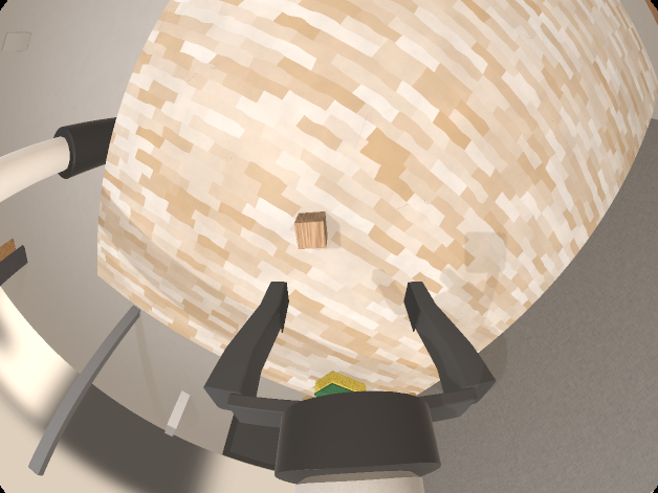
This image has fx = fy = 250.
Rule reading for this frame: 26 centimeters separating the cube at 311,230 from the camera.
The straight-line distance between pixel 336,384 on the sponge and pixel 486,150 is 42.2 centimeters.
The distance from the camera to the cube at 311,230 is 26 centimeters.
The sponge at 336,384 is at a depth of 39.7 centimeters.
